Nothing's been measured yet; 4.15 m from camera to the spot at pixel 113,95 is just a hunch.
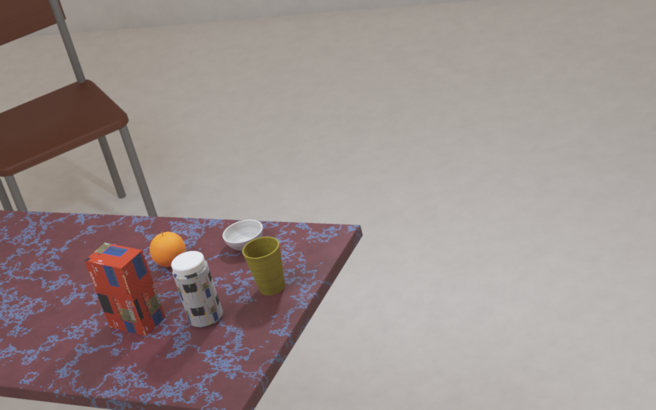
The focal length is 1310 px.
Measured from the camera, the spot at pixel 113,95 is 5.36 m away.
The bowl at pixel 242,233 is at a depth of 2.8 m.
